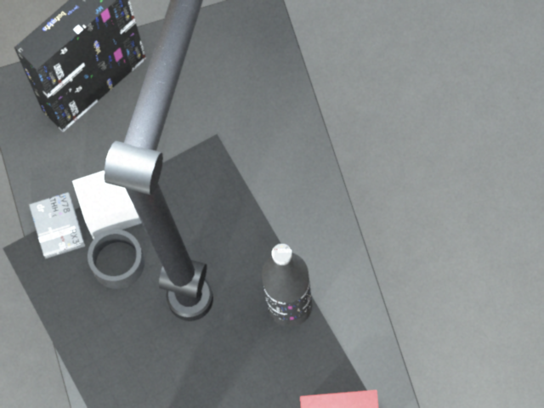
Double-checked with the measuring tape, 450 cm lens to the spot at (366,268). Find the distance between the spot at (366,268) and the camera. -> 450 cm
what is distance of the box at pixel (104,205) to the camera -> ~444 cm
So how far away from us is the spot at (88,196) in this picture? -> ~445 cm
